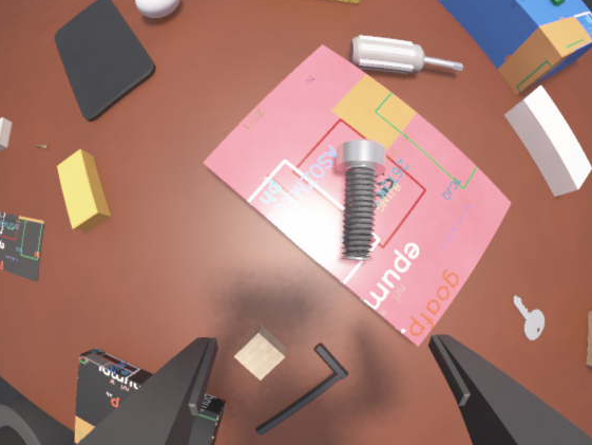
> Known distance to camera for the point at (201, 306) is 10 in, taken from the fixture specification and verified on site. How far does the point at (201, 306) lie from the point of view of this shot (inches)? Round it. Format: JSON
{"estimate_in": 10}
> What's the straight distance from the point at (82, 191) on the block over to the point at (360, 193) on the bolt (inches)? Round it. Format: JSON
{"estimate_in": 10}
